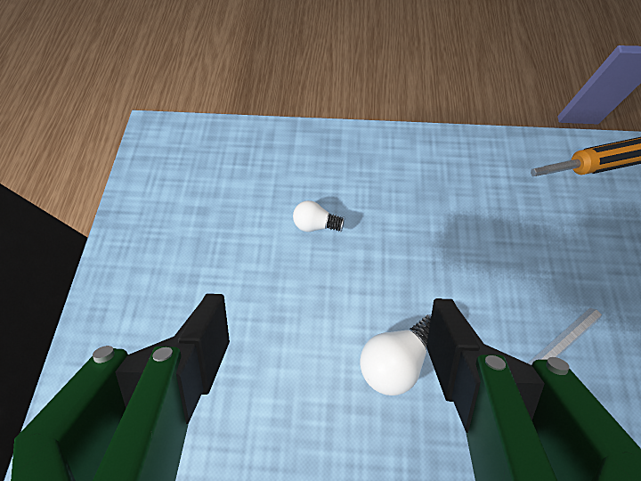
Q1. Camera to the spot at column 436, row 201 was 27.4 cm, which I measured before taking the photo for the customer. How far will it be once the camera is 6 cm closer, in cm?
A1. 21.4 cm

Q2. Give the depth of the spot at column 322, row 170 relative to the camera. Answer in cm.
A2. about 28.7 cm

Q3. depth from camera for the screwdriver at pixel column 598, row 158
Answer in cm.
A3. about 26.4 cm

